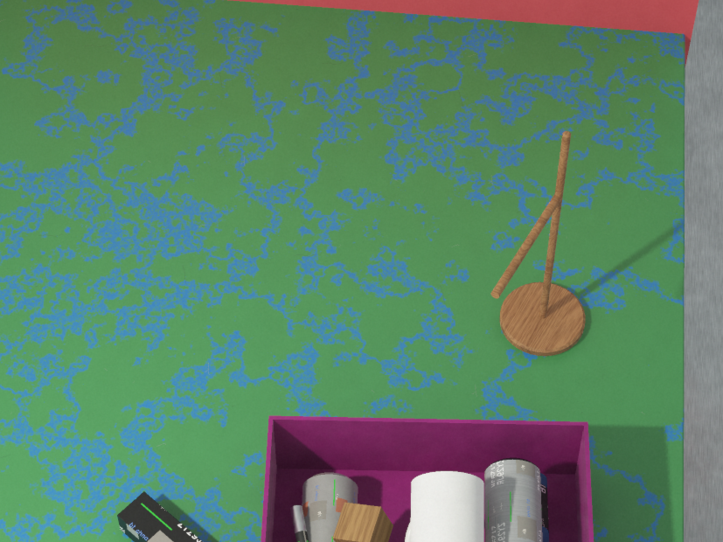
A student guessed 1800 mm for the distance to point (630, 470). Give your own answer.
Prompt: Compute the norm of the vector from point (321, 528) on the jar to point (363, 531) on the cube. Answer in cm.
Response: ~8 cm

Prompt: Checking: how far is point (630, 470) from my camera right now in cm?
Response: ~237 cm

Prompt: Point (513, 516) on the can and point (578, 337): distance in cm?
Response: ~36 cm

